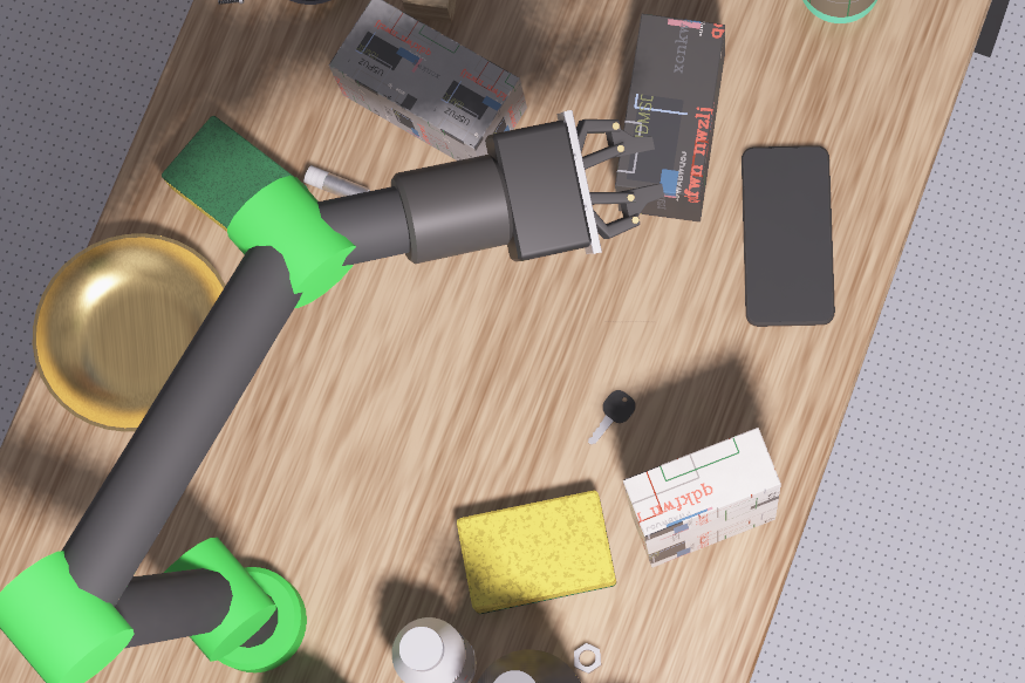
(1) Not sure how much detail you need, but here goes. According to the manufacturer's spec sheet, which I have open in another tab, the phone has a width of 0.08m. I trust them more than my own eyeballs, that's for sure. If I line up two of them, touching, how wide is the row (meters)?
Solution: 0.16
